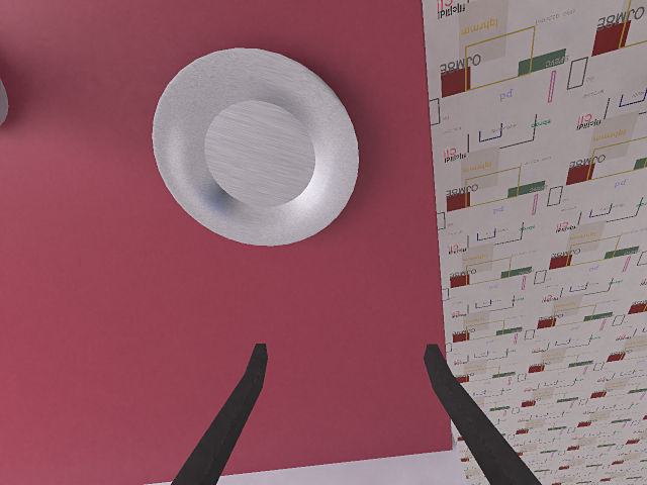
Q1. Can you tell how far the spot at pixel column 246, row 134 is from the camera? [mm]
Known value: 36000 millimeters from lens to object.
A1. About 289 millimeters, going by the photo. Is 36000 millimeters a typo?

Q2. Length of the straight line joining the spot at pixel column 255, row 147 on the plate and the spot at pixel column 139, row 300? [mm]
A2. 277 millimeters

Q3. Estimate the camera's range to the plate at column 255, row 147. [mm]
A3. 296 millimeters

